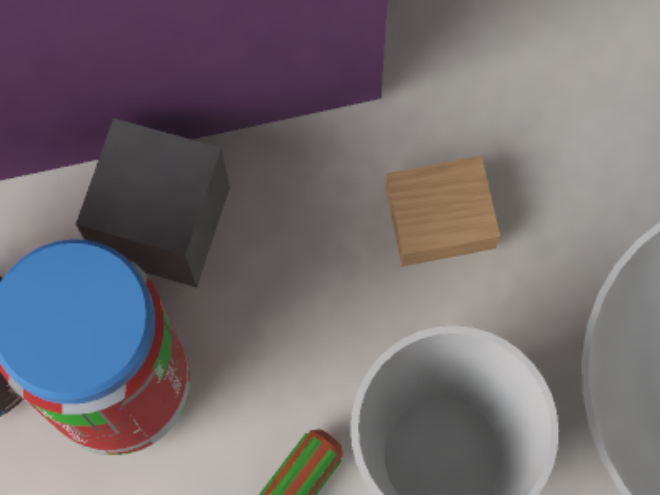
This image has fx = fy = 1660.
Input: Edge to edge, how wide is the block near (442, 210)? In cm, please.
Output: The physical width of the block near (442, 210) comes out to 4.4 centimeters.
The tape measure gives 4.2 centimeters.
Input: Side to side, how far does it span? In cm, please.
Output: The width across the block near (442, 210) works out to 4.2 centimeters.
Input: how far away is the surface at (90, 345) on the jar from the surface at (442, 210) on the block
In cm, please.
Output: The Euclidean distance from the surface at (442, 210) on the block to the surface at (90, 345) on the jar measures 18.5 centimeters.
